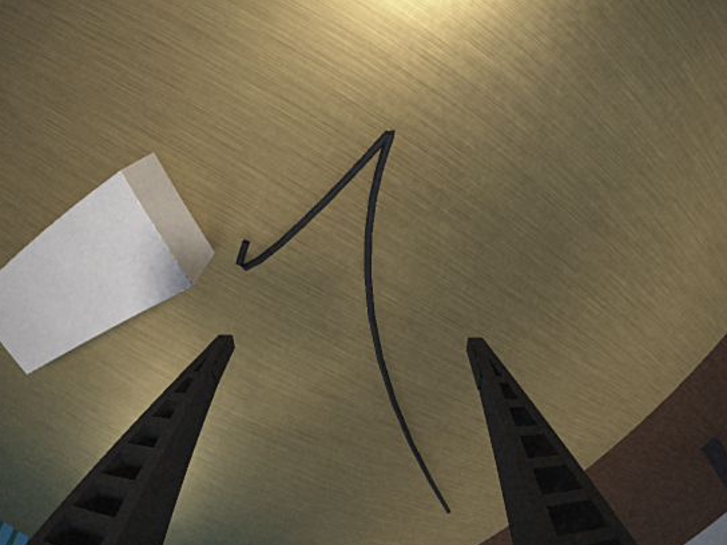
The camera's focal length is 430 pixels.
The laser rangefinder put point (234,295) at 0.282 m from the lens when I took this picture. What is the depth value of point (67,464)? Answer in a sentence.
That's 0.386 m.
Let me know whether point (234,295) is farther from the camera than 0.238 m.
yes
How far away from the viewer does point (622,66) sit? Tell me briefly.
0.212 m.
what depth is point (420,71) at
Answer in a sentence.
The camera is 0.218 m from point (420,71).
